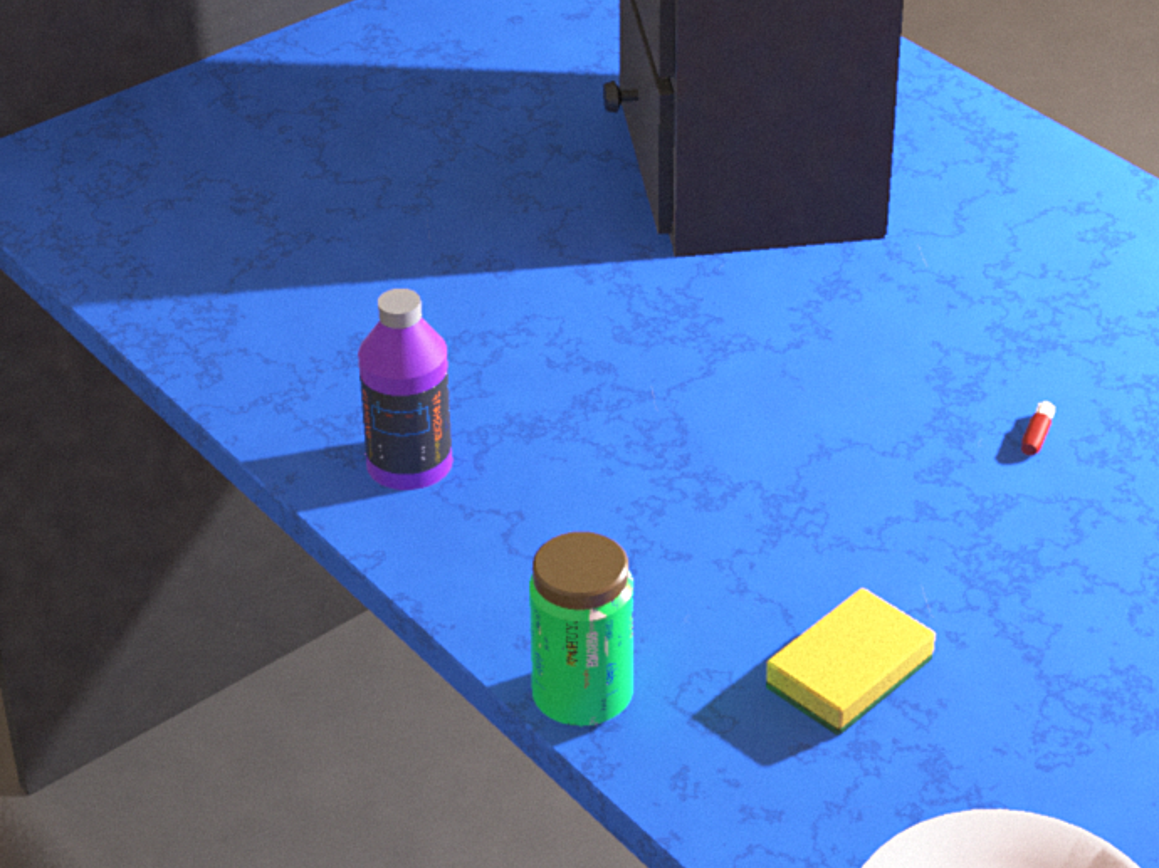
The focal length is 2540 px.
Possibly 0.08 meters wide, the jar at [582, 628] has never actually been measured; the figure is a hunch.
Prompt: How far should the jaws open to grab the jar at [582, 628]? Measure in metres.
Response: 0.06

